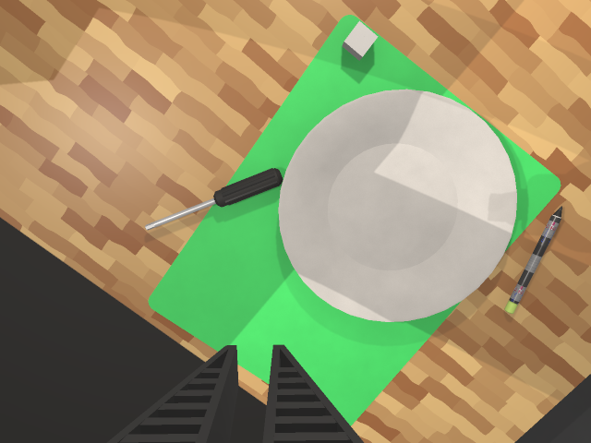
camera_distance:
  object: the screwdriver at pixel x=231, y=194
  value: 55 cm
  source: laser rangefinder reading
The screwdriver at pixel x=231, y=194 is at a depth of 55 cm.
